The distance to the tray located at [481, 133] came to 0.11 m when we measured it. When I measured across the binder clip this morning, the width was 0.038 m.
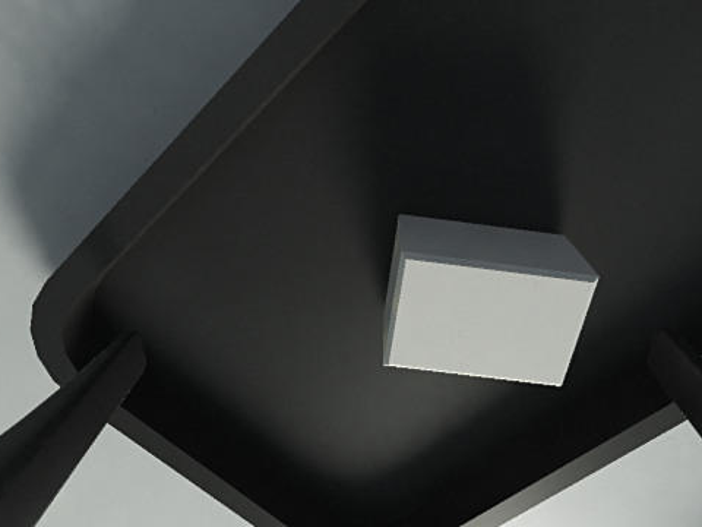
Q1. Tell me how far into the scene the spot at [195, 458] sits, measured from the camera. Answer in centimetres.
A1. 13.7 cm

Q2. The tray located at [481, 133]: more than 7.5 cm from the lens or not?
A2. Yes

